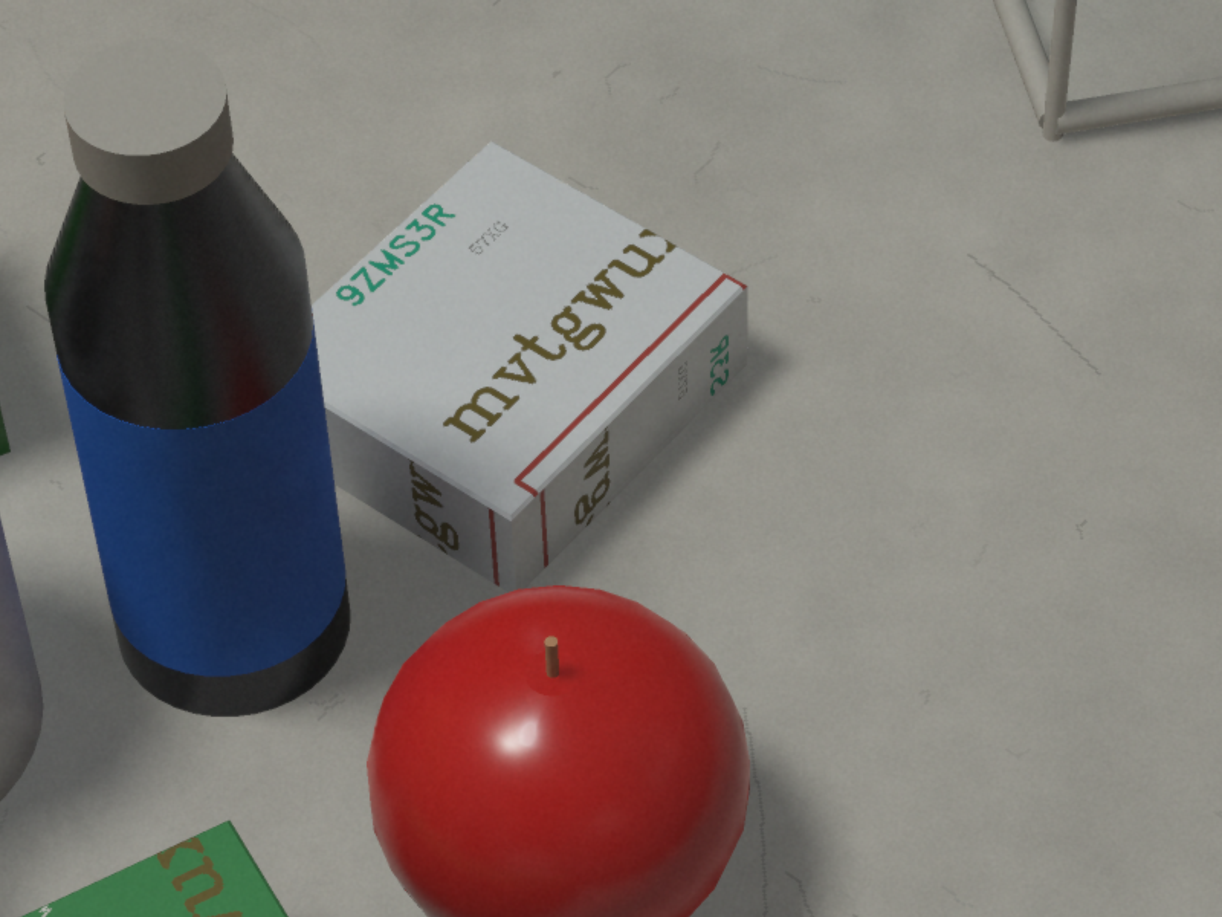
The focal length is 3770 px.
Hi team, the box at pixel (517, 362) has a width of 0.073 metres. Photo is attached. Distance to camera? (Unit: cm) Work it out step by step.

Actual span = 7.3 cm (given)
Opposite edges: (364, 501), (638, 224)
Span in the image = sqrt((638 - 364)^2 + (501 - 224)^2) = 390 px
Distance from the camera = focal length * actual span / span in the image = 3770 * 7.3 / 390 = 70.6 cm
